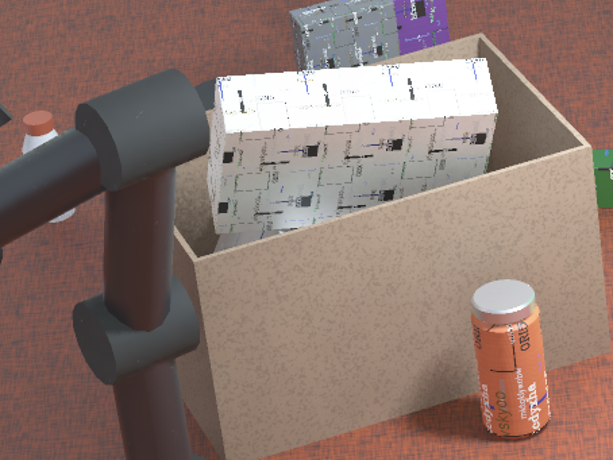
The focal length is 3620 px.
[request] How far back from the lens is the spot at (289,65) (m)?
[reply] 3.95 m.
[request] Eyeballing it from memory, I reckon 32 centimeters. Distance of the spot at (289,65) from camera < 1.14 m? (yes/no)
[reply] No.
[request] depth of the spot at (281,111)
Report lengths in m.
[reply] 3.19 m.
